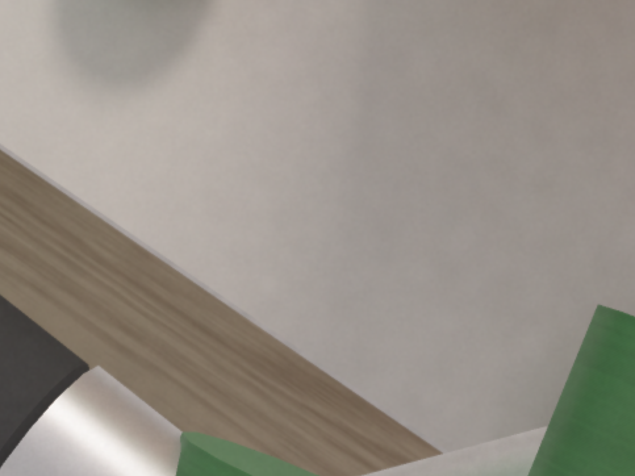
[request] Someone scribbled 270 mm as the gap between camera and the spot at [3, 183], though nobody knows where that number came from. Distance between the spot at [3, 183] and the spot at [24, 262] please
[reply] approx. 62 mm
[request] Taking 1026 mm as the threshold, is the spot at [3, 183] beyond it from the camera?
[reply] yep
